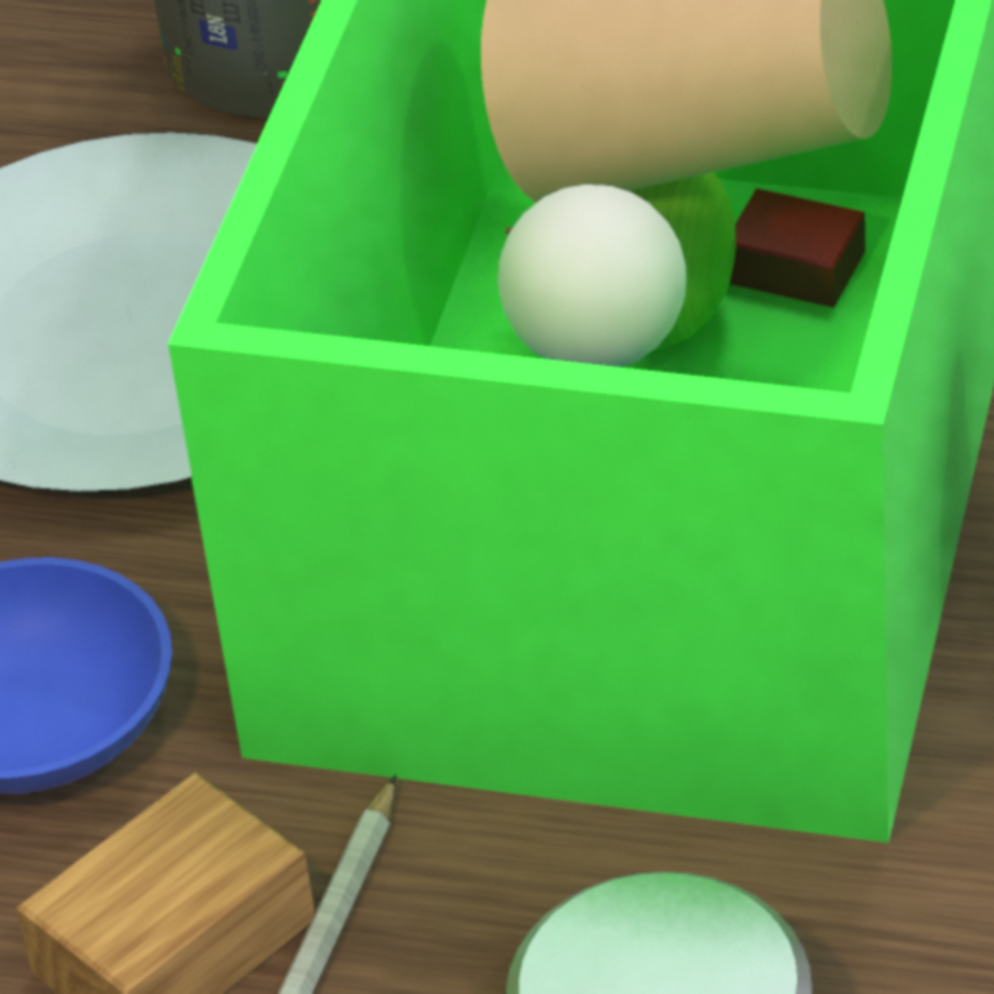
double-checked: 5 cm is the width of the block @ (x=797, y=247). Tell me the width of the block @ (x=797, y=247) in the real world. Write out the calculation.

True size ≈ 5.0 cm (from the question)
There's nothing to calculate: the width is 5.0 cm.
